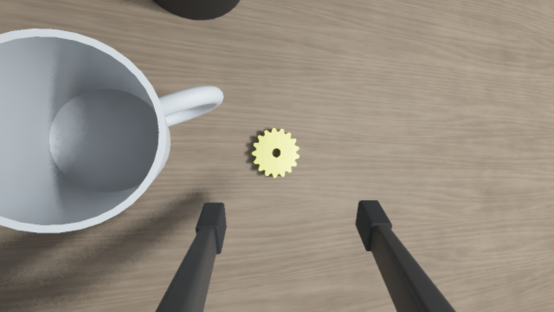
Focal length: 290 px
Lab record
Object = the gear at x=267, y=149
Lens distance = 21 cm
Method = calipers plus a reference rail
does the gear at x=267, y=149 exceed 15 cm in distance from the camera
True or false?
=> true
